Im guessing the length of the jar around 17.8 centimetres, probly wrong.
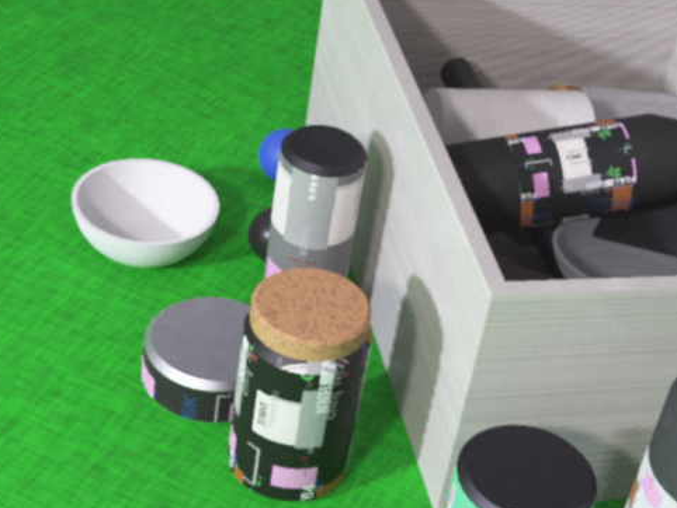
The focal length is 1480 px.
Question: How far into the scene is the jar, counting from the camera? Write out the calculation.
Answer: Real span ≈ 13.4 cm
Edges: (277, 498), (318, 270)
Span in the image = √((318 − 277)² + (498 − 270)²) = 232 px
Depth = focal length × real span ÷ span in the image = 1480 × 13.4 ÷ 232 = 85.5 cm
